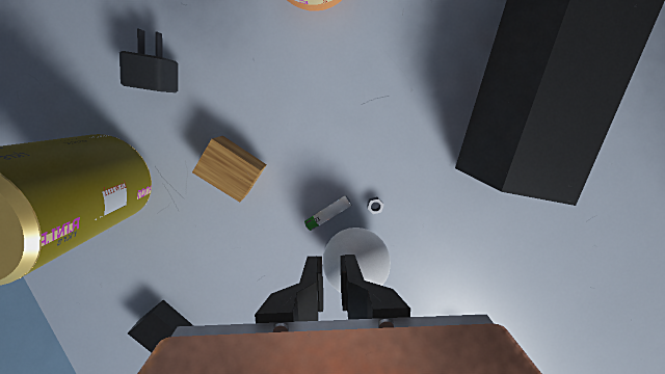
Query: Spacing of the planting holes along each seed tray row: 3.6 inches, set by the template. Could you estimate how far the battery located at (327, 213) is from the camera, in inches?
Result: approximately 10.1 inches
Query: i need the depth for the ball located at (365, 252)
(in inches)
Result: approximately 8.8 inches
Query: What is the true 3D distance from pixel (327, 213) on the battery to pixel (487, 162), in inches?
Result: approximately 5.1 inches
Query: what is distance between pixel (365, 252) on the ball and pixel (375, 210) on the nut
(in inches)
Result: approximately 2 inches
